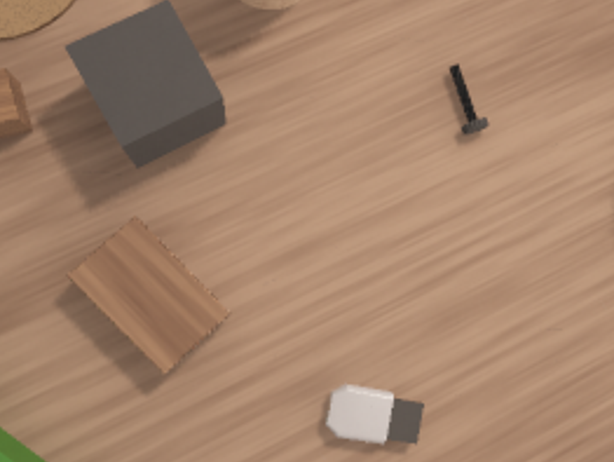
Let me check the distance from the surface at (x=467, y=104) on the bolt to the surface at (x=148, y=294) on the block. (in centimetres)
18.9 cm

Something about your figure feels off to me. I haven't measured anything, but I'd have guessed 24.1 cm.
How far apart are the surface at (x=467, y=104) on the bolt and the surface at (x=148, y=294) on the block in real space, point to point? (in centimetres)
18.9 cm

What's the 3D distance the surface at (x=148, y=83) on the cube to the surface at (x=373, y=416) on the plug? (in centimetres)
18.9 cm

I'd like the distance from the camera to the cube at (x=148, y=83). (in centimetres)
35.5 cm

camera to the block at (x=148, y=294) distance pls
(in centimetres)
37 cm

